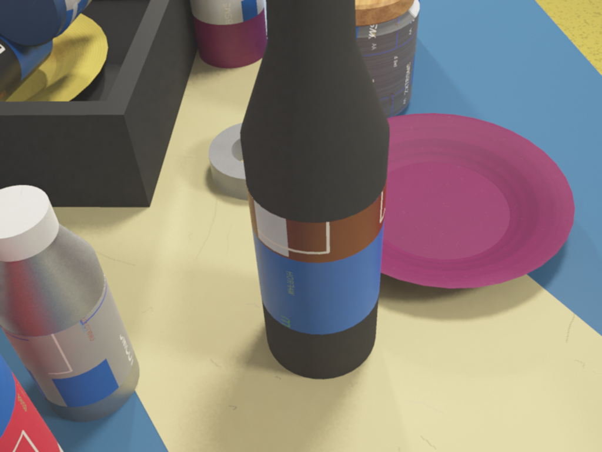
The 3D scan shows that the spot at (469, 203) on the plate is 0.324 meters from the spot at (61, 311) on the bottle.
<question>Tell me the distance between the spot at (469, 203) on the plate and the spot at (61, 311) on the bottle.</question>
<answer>0.324 meters</answer>
